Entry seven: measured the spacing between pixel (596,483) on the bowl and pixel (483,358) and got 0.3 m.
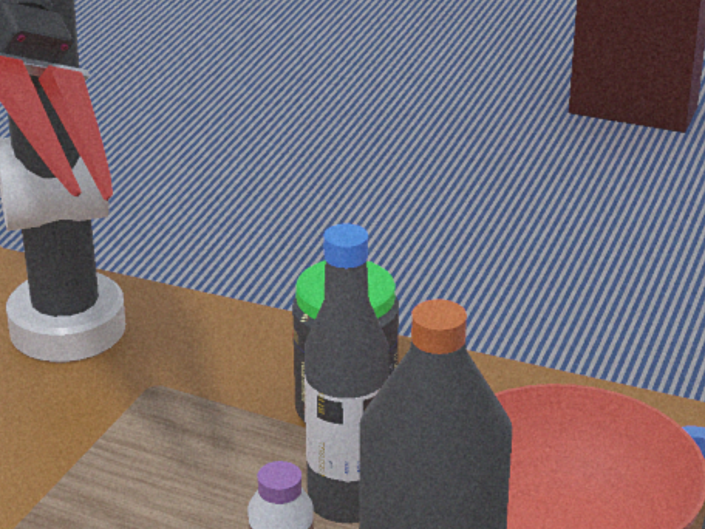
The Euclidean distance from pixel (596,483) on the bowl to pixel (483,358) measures 0.3 m.
